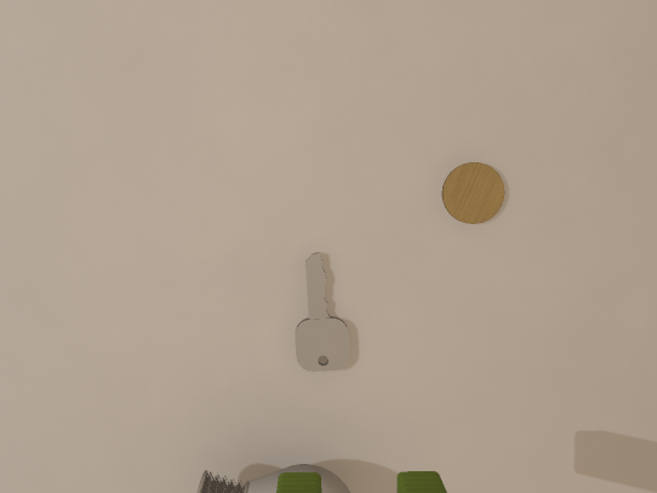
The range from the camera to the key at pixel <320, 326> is 230mm.
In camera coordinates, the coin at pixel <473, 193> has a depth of 227mm.
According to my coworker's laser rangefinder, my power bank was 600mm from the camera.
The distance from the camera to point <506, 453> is 240mm.
